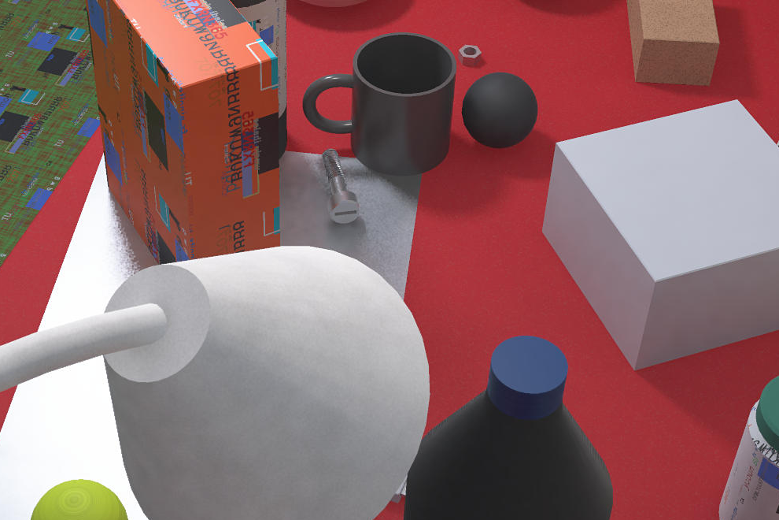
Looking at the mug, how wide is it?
Approx. 10.8 centimetres.
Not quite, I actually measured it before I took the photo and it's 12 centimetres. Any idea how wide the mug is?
12 centimetres.
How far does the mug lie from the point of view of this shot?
Approx. 121.9 centimetres.
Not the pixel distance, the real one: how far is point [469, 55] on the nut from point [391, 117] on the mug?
Approx. 17.5 centimetres.
